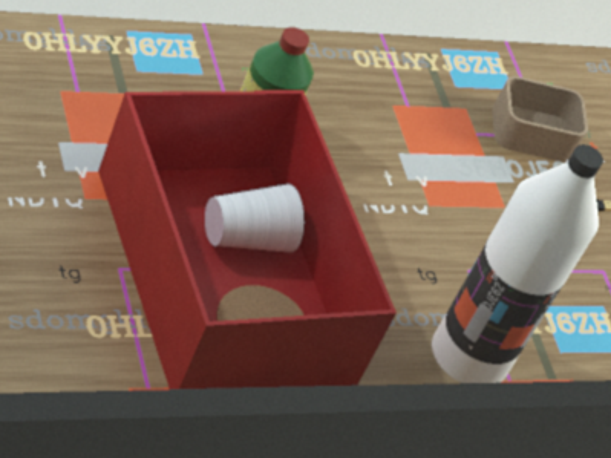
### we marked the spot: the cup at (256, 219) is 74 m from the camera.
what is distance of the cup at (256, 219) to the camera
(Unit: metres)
It looks closer to 2.04 m, so I'd double-check that 74 m.

